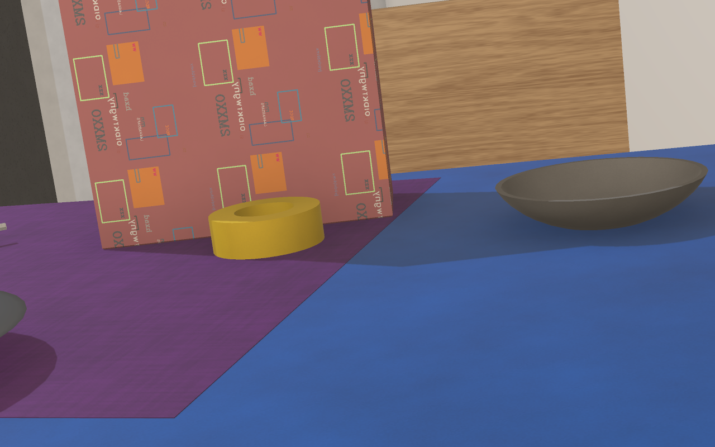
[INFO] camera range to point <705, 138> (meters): 4.146
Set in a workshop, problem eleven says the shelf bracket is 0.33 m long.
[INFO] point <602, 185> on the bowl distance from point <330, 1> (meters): 0.174
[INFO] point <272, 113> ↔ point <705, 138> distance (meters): 3.768
